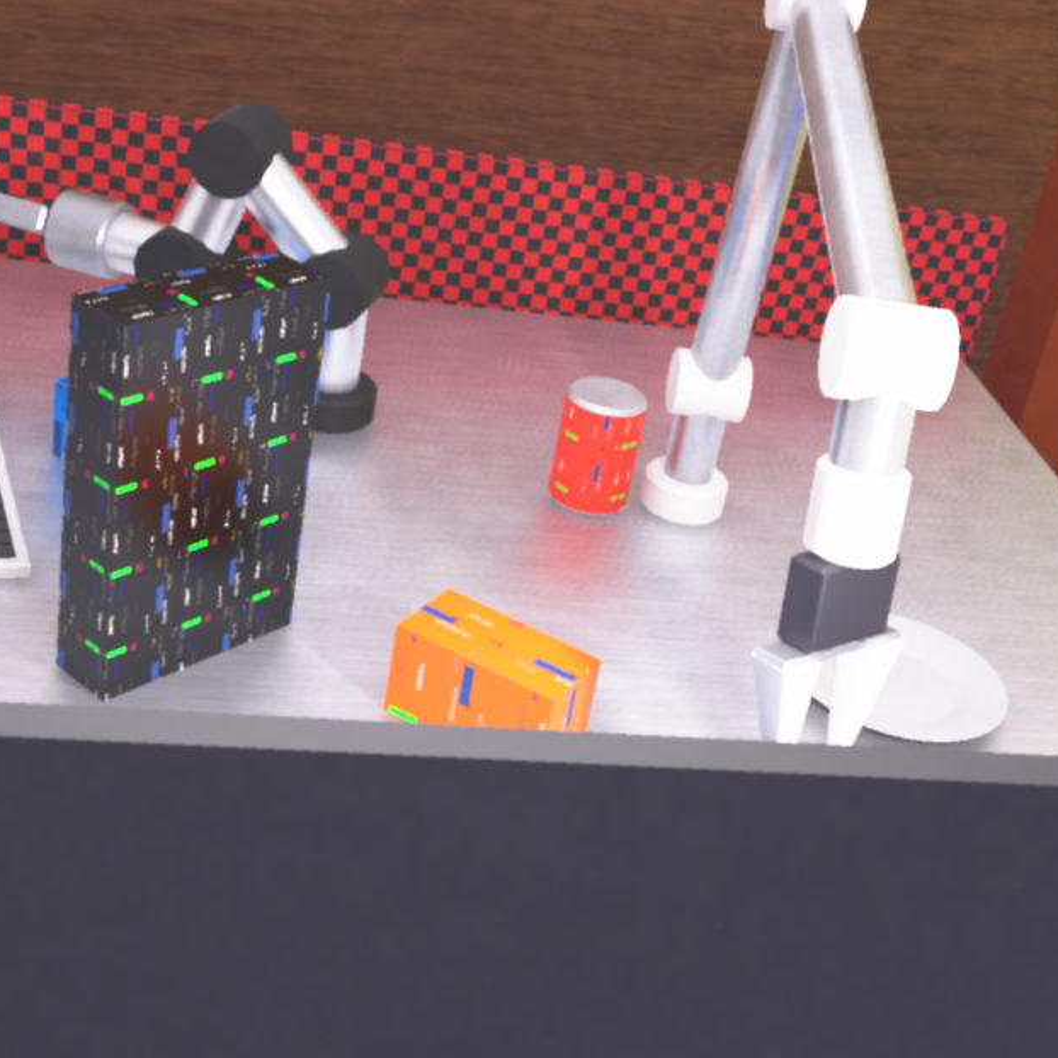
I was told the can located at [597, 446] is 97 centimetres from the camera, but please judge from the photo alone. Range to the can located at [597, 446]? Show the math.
Actual size ≈ 12.5 cm
Endpoints: (583, 515), (610, 379)
Apparent size = √((610 - 583)² + (515 - 379)²) = 139 px
Focal length ≈ 1740 px
Distance from the camera = focal length · actual size / apparent size = 1740 · 12.5 / 139 = 156.5 cm
